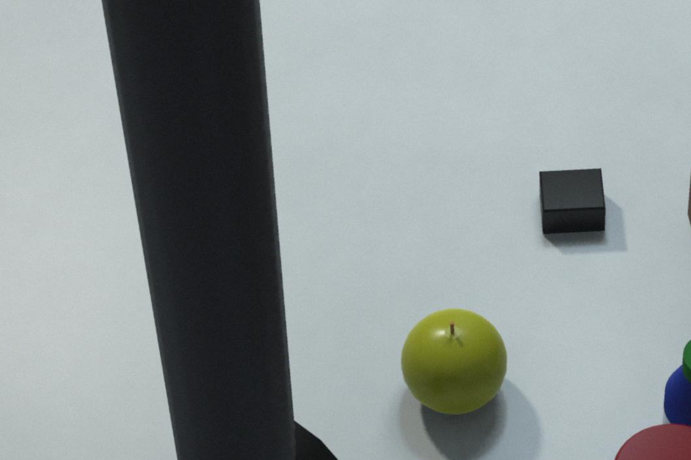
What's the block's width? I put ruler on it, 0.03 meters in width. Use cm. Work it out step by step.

Real span = 3.0 cm (given)
So the width is 3.0 cm.
